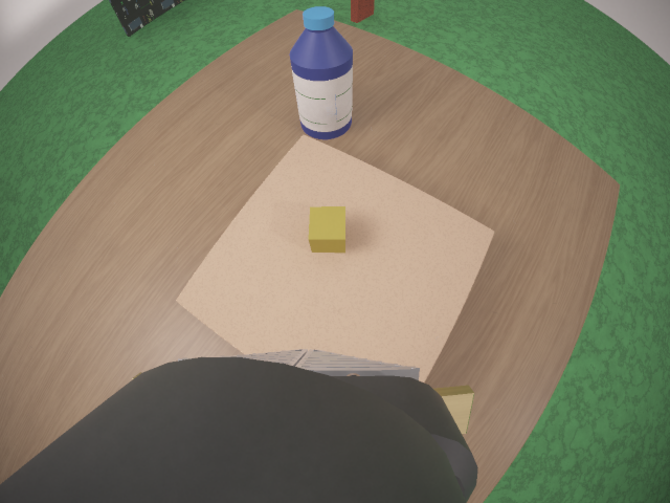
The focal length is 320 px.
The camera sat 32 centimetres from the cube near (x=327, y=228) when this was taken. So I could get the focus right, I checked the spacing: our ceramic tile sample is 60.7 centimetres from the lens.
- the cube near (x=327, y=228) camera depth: 32 centimetres
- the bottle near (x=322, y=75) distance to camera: 38.3 centimetres
